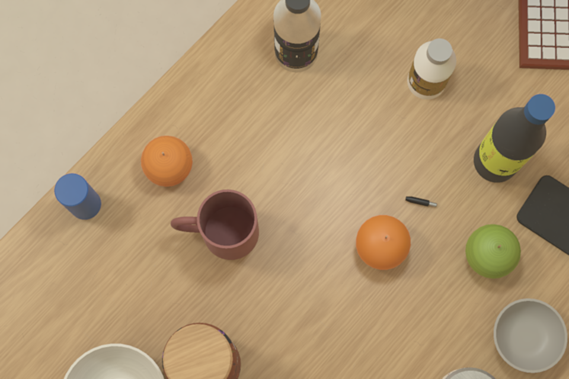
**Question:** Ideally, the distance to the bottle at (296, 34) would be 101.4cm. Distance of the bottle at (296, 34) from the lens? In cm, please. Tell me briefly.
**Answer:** About 116.9 cm.

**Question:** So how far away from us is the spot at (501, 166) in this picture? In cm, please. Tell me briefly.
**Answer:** 118.2 cm, roughly.

